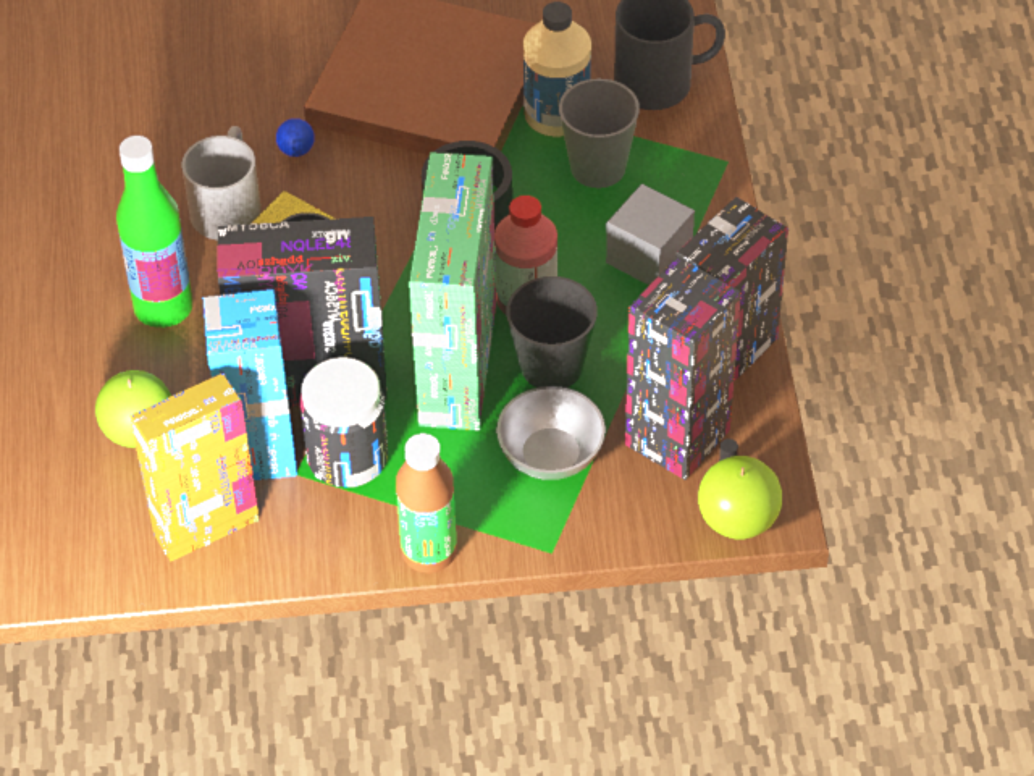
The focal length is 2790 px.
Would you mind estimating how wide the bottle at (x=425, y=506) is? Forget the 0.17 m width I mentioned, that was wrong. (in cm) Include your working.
Distance ≈ 252.1 cm
Opposite edges: (397, 505), (452, 502)
Size in pixels = √((452 − 397)² + (505 − 502)²) = 55 px
True size = distance × size in pixels ÷ focal length = 252.1 × 55 ÷ 2790 = 5.0 cm
